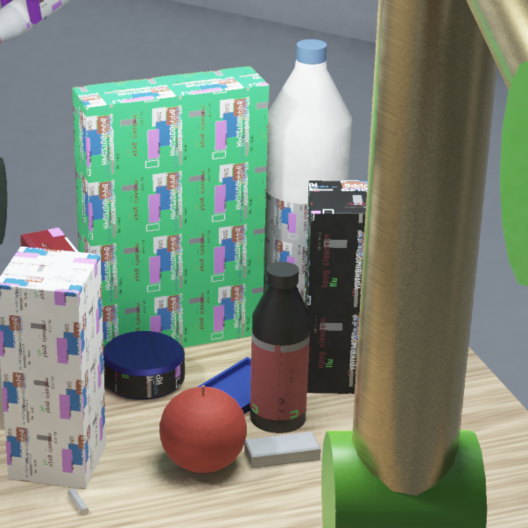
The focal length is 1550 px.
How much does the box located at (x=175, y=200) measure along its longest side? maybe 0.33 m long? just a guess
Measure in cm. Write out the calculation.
Depth ≈ 157.7 cm
Endpoints: (170, 76), (180, 342)
Size in pixels = √((180 - 170)² + (342 - 76)²) = 266 px
Real size = depth · size in pixels / focal length = 157.7 · 266 / 1550 = 27.1 cm
